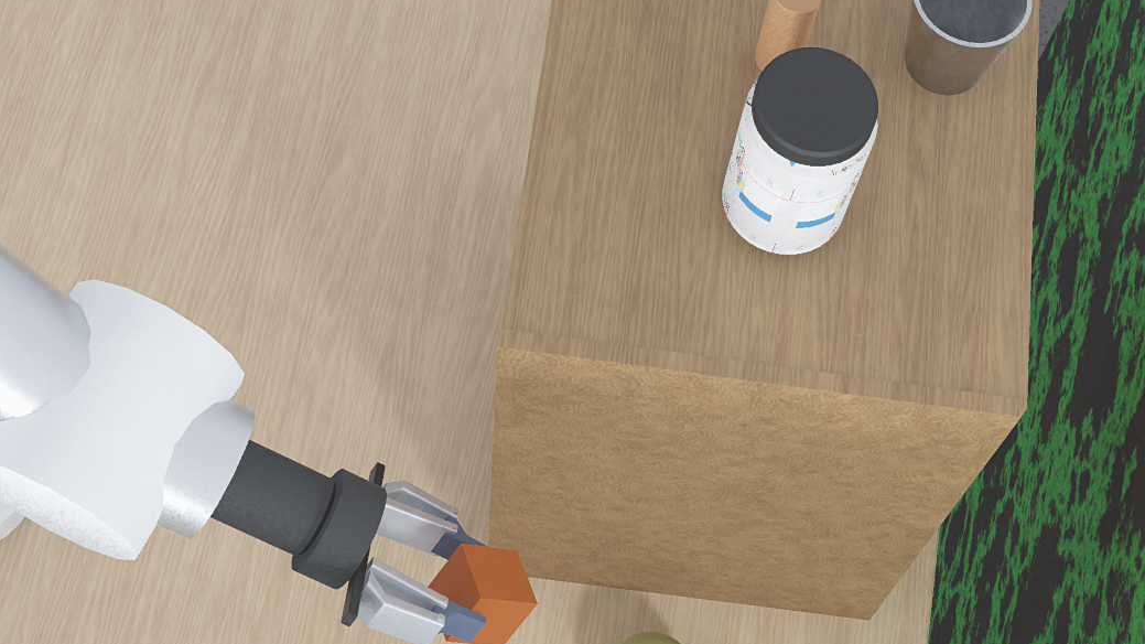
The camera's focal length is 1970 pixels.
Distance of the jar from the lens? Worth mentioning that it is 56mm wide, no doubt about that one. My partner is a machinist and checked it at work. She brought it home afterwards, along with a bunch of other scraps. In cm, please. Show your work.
Physical span ≈ 5.6 cm, as given
Endpoints: (739, 126), (859, 174)
Apparent span = sqrt((859 - 739)^2 + (174 - 126)^2) = 129 px
Distance = focal length * physical span / apparent span = 1970 * 5.6 / 129 = 85.5 cm
